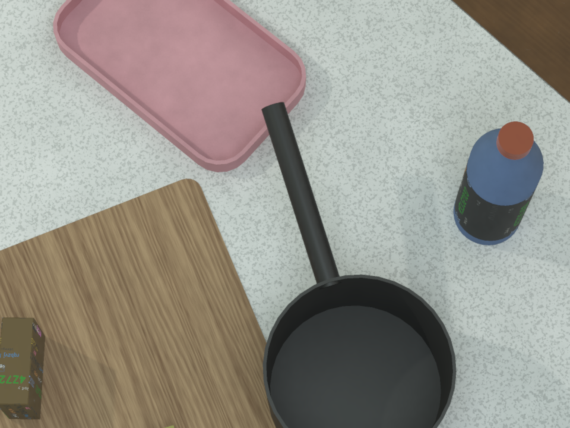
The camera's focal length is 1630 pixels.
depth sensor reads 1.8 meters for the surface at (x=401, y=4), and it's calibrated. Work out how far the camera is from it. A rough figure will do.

Depth: 1.8 meters.

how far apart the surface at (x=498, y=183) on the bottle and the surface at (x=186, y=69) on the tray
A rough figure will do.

I get 0.4 meters.

